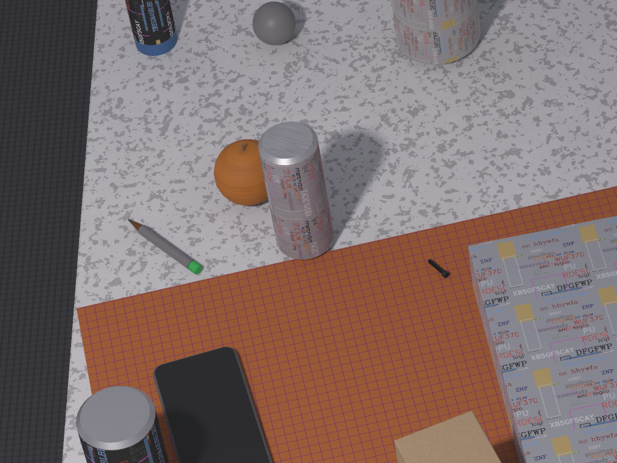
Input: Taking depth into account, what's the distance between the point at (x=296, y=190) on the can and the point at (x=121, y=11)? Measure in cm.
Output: Approximately 42 cm.
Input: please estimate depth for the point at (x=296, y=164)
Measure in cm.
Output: Approximately 235 cm.
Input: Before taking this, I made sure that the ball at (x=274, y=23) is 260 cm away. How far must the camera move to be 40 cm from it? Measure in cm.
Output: 220 cm.
